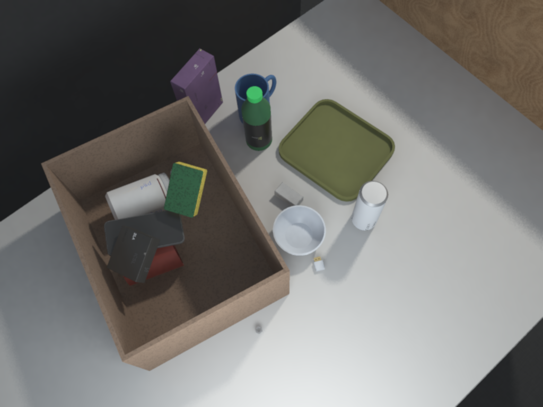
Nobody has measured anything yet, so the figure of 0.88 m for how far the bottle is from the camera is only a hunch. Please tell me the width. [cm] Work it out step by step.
Distance ~ 101.5 cm
Opposite edges: (243, 119), (271, 117)
Size in the image = sqrt((271 - 243)**2 + (119 - 117)**2) = 28 px
Focal length ~ 500 px
Real size = distance * size in the image / focal length = 101.5 * 28 / 500 = 5.7 cm
